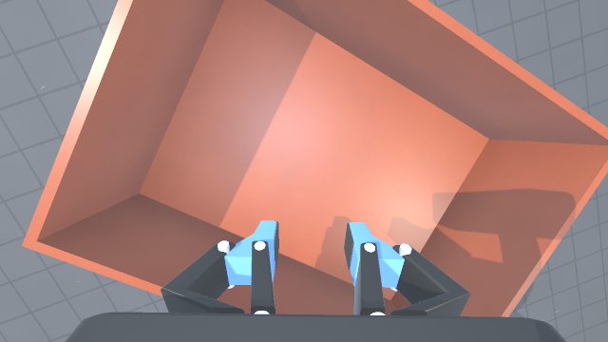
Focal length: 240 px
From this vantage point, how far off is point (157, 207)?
6.6 inches
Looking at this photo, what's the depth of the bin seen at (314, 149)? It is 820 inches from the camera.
It looks closer to 7.1 inches, so I'd double-check that 820 inches.
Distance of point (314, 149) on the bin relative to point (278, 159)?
1.1 inches
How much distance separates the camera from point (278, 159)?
7.1 inches
